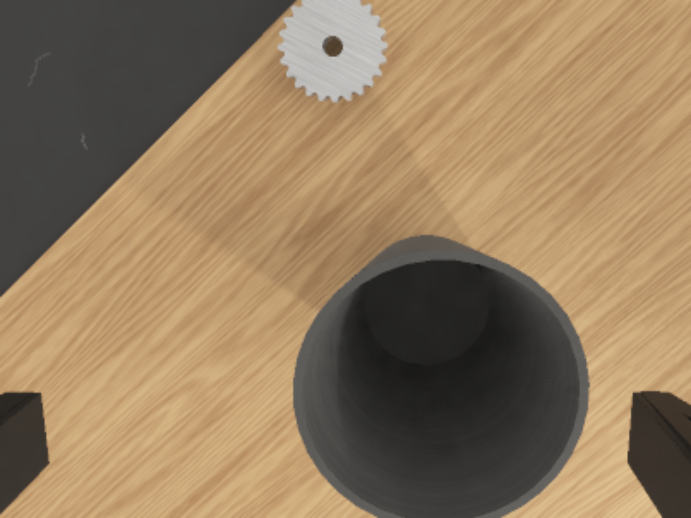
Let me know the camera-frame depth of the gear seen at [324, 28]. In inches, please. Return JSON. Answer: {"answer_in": 10.4}
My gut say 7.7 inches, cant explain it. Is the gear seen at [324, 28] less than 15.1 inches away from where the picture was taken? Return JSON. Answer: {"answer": true}
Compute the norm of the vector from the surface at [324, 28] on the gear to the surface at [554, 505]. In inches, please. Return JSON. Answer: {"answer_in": 9.8}
